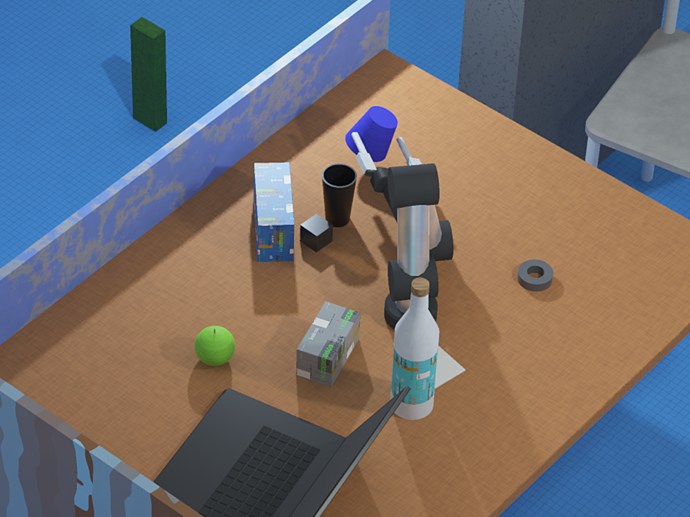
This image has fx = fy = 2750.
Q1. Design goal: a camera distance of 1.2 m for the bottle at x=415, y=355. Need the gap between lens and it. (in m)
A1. 4.69

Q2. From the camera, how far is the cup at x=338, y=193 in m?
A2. 5.07

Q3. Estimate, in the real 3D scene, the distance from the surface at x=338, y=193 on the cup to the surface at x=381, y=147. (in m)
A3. 0.16

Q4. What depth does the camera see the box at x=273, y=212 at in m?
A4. 5.03

